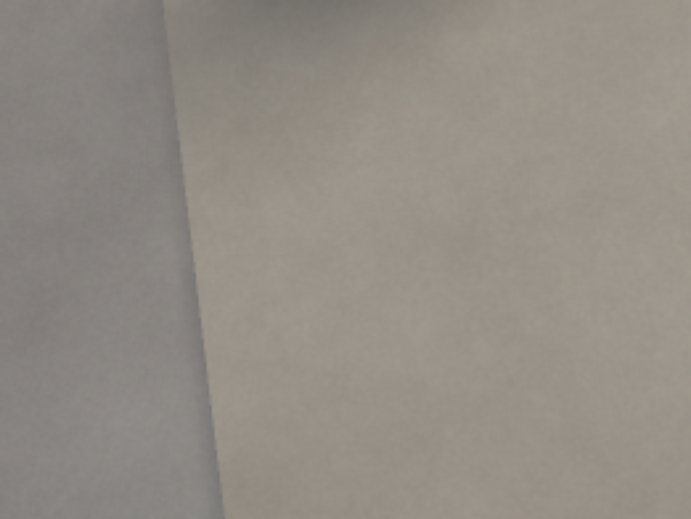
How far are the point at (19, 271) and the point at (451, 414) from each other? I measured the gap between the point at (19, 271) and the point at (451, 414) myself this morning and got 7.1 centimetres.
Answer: 7.1 centimetres
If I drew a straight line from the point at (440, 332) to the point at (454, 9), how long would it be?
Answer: Approximately 5.8 centimetres
